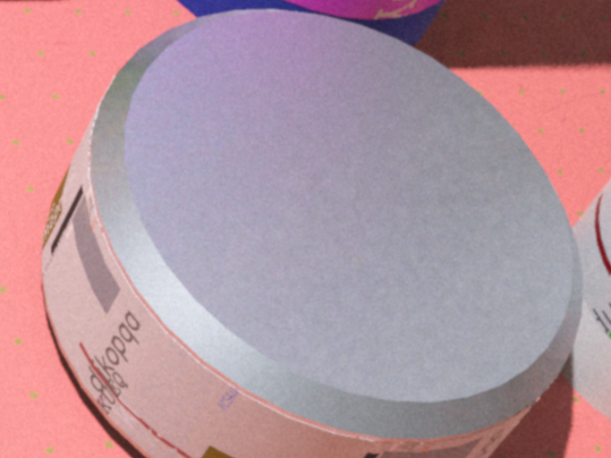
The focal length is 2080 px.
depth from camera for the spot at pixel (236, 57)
33.7 cm

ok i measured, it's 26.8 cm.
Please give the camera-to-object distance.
26.8 cm

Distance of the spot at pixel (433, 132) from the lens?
27.4 cm

